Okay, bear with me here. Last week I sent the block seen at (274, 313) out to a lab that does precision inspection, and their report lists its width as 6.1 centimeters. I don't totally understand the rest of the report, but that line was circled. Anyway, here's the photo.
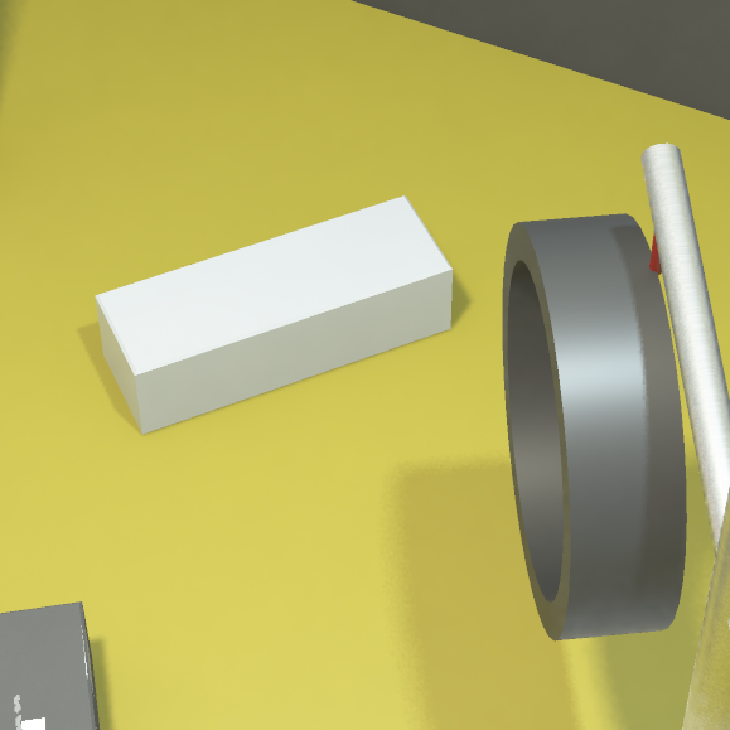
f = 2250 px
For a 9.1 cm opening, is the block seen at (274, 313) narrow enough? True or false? true
